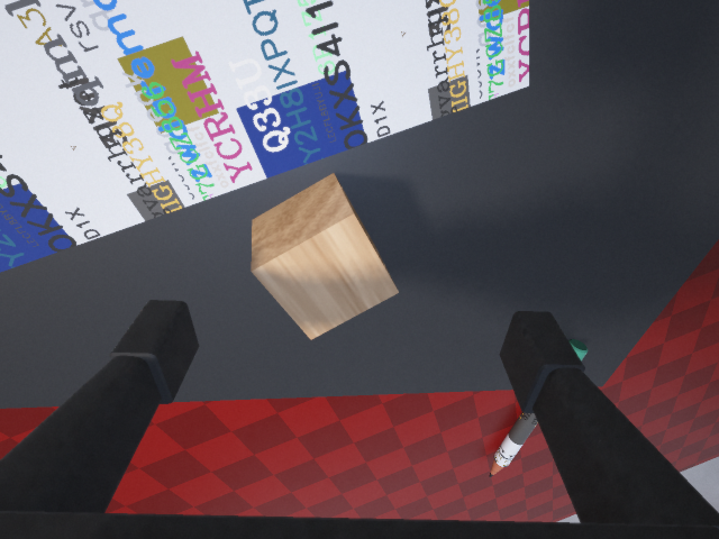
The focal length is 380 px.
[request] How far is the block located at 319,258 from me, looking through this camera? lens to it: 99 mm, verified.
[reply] 99 mm
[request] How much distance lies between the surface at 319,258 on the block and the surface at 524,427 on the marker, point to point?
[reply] 182 mm
